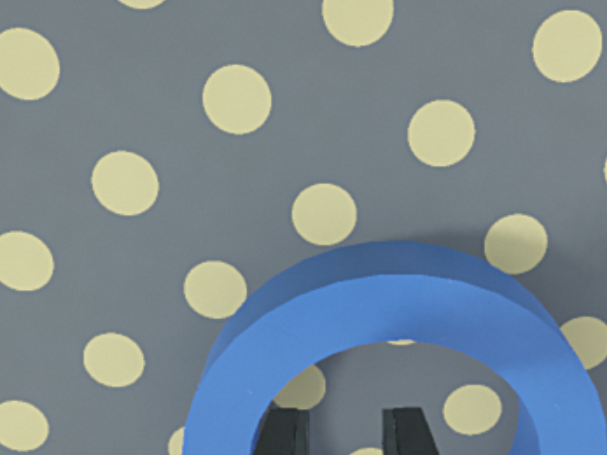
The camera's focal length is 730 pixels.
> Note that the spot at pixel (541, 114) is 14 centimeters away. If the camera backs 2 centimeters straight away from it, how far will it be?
That would be 16 centimeters.
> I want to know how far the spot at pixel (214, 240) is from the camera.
15.1 centimeters.
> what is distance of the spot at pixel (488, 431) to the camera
The camera is 16.3 centimeters from the spot at pixel (488, 431).
